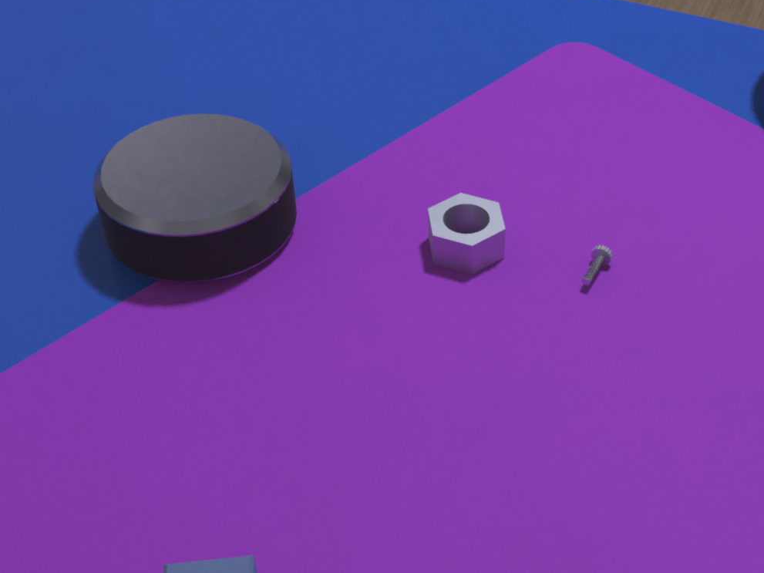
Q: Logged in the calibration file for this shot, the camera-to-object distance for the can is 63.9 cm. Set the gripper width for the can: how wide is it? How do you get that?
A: Depth ≈ 63.9 cm (given)
Edge pixels: (99, 214), (293, 182)
Apparent size = √((293 − 99)² + (214 − 182)²) = 197 px
Focal length ≈ 1280 px
Real size = depth × apparent size ÷ focal length = 63.9 × 197 ÷ 1280 = 9.8 cm
